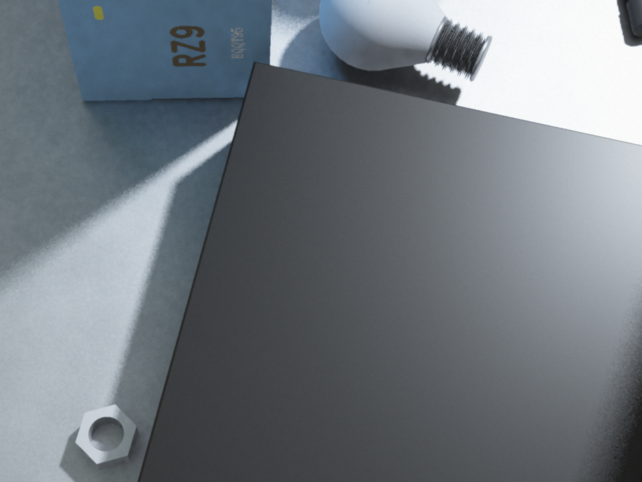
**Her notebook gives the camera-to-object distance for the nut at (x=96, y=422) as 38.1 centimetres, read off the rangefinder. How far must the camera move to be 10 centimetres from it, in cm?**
28.1 centimetres

